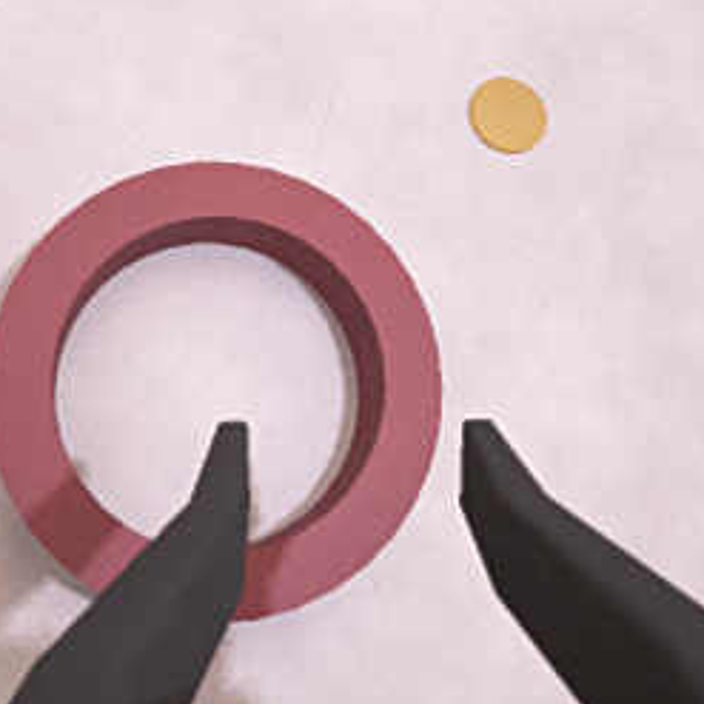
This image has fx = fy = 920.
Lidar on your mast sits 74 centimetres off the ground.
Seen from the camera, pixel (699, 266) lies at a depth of 27.5 centimetres.
